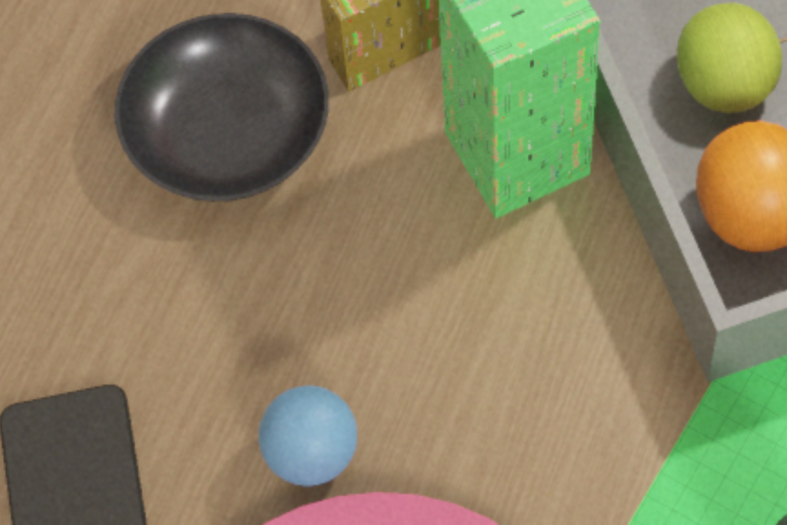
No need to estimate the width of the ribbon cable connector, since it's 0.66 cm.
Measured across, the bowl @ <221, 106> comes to 13 cm.
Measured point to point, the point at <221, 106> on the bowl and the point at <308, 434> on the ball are 25 cm apart.
